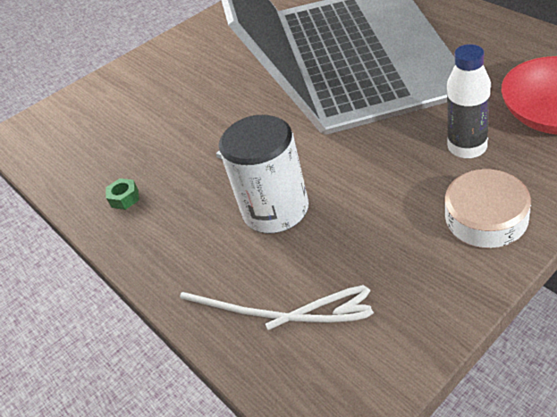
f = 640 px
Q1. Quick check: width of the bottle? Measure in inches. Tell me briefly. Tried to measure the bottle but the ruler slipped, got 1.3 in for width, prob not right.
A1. The bottle has a width of 1.8 in.

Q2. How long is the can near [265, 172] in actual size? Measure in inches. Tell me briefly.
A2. The longest visible dimension of the can near [265, 172] is 4.9 in.

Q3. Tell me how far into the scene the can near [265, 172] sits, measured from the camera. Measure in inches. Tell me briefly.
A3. The can near [265, 172] is at a depth of 24.6 in.

